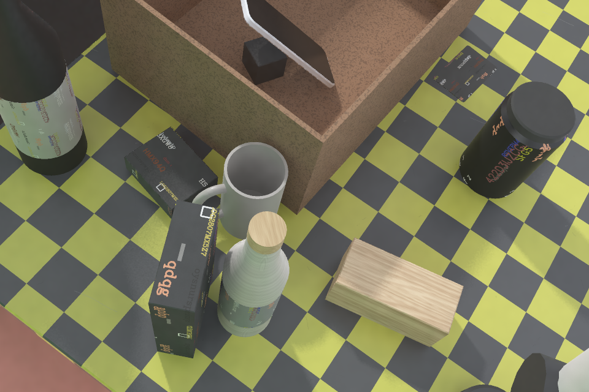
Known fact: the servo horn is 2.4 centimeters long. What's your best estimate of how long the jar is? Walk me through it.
Depth ≈ 76.4 cm
Edge pixels: (468, 185), (562, 91)
Size in the image = sqrt((562 - 468)^2 + (185 - 91)^2) = 133 px
Focal length ≈ 650 px
Real size = depth * size in the image / focal length = 76.4 * 133 / 650 = 15.6 cm
